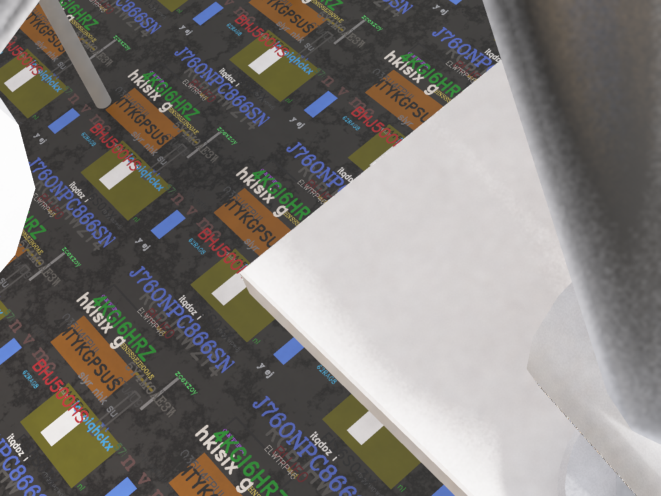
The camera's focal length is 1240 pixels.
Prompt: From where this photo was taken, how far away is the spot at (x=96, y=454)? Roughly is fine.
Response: 173 cm

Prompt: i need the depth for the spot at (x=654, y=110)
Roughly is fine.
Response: 27 cm

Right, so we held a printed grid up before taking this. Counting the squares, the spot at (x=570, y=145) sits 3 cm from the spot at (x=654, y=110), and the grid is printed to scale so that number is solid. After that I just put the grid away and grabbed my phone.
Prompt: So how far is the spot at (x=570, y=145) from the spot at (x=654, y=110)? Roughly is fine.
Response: 3 cm

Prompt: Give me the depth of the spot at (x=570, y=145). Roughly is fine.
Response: 28 cm

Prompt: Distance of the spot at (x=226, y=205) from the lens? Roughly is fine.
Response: 181 cm

